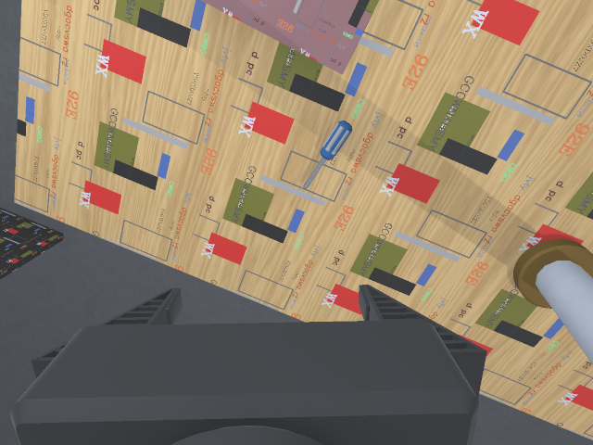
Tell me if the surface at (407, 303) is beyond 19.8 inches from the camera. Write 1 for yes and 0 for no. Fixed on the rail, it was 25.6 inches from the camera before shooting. 1
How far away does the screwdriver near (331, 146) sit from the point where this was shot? approximately 21.2 inches
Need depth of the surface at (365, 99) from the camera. approximately 20.7 inches
